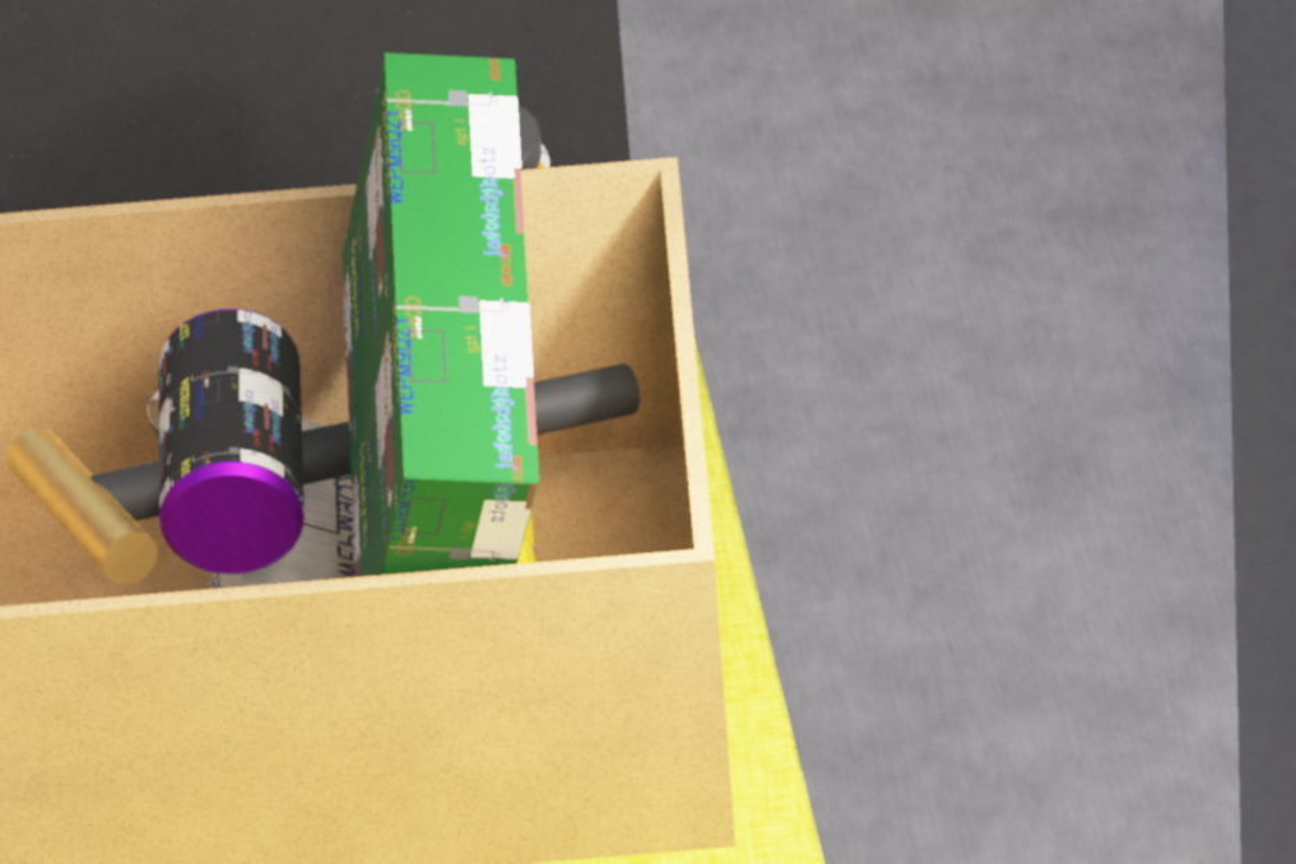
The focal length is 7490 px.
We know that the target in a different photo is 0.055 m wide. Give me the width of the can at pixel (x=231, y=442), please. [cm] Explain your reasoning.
Distance from the camera ~ 342.7 cm
Edge pixels: (160, 441), (301, 441)
Apparent span = 301 - 160 = 141 px
Physical span = distance from the camera * apparent span / focal length = 342.7 * 141 / 7490 = 6.5 cm
